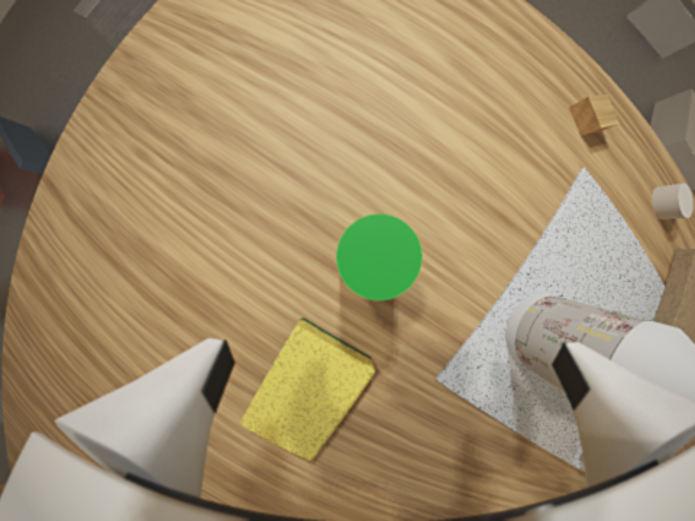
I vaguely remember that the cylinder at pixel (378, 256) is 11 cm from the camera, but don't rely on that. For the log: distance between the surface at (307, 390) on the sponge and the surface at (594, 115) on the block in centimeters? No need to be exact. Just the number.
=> 29
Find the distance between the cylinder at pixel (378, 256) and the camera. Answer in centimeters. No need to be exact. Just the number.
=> 12
